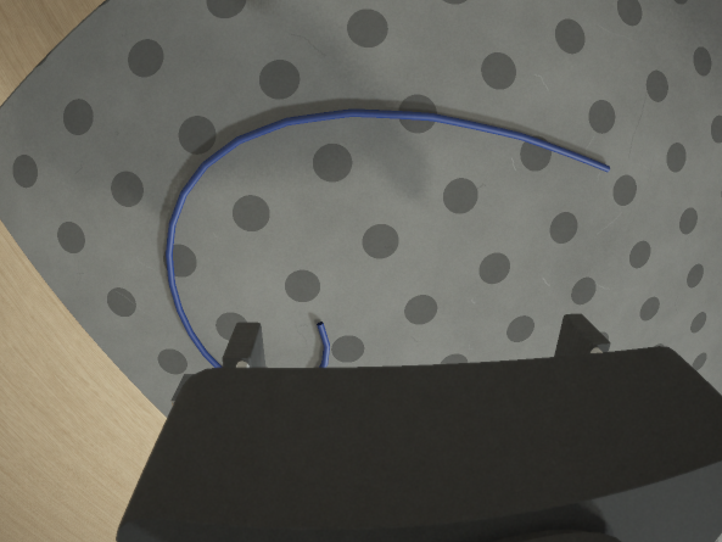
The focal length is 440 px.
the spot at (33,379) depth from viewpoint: 50 in.
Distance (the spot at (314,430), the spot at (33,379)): 68 in.
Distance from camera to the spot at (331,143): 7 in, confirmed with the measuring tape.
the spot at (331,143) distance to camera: 7 in.
